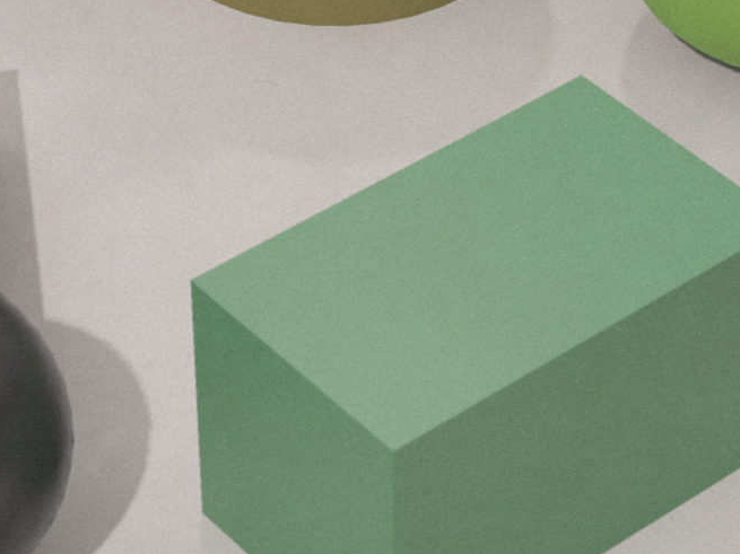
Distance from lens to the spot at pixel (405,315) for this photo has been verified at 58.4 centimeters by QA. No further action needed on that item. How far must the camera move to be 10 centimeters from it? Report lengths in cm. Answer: 48.4 centimeters.
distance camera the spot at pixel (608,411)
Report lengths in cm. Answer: 59.7 centimeters.
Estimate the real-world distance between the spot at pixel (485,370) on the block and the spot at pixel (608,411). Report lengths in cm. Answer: 3.4 centimeters.
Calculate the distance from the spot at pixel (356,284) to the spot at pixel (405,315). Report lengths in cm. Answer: 1.2 centimeters.
